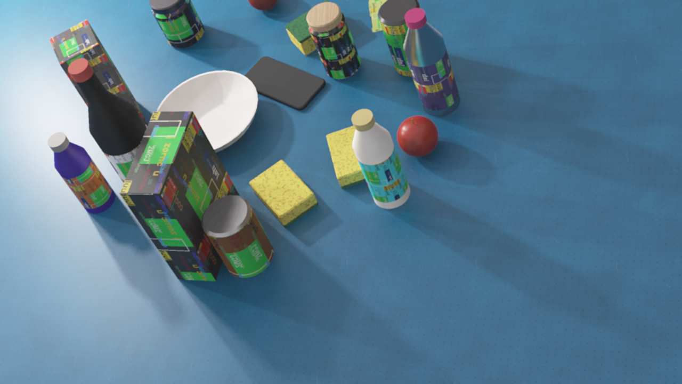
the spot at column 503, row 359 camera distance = 1.46 meters
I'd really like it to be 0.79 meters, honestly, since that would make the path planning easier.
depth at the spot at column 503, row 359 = 1.46 meters
